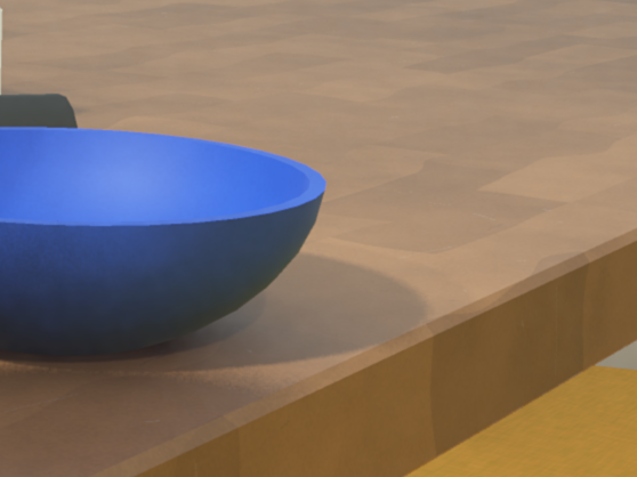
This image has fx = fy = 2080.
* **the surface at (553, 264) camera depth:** 0.47 m
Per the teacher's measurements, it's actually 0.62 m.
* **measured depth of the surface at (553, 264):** 0.62 m
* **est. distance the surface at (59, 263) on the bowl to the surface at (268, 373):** 0.06 m
